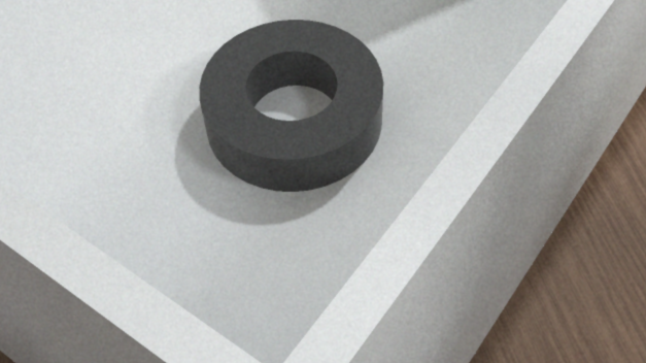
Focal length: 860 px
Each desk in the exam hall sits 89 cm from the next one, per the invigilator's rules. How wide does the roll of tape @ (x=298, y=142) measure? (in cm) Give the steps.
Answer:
Depth ≈ 29.5 cm
Opposite edges: (201, 105), (382, 105)
Size in the image = 382 − 201 = 181 px
Physical size = depth × size in the image ÷ focal length = 29.5 × 181 ÷ 860 = 6.2 cm
